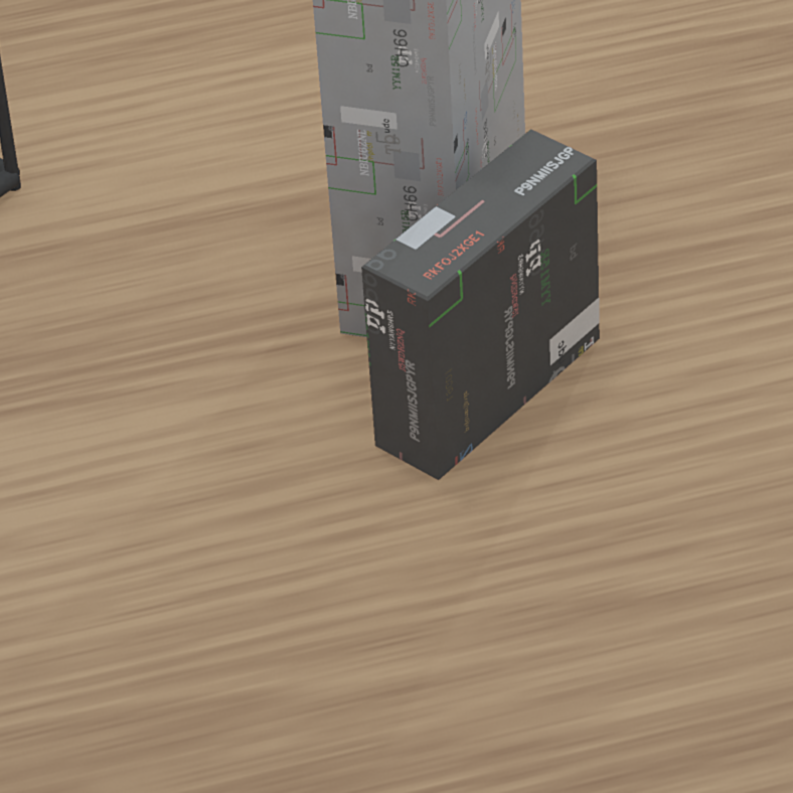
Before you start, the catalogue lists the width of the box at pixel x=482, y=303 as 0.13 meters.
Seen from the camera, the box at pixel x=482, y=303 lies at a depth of 1.472 meters.
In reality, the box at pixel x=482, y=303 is 0.13 meters wide.
